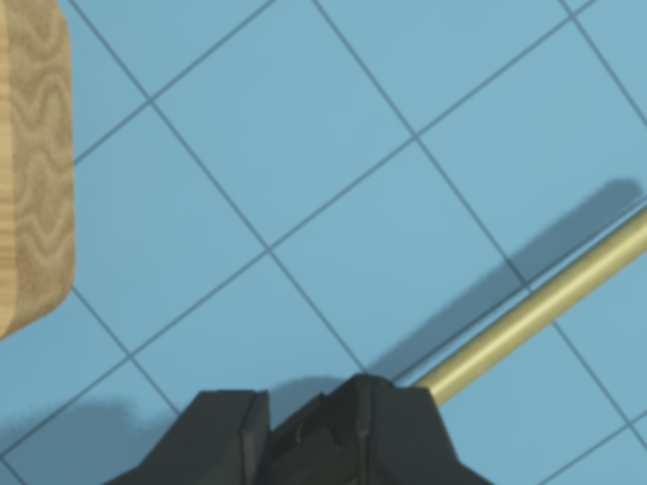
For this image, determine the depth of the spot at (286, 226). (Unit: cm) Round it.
It's about 15 cm away.

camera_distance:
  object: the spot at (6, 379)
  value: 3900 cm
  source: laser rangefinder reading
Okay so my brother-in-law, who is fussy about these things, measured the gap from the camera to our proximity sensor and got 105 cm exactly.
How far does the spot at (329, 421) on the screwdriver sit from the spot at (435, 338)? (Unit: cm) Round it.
Just about 3 cm.

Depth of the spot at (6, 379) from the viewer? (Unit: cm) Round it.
It looks closer to 16 cm, so I'd double-check that 3900 cm.

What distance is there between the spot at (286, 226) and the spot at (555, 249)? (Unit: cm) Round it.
Roughly 5 cm in a straight line.

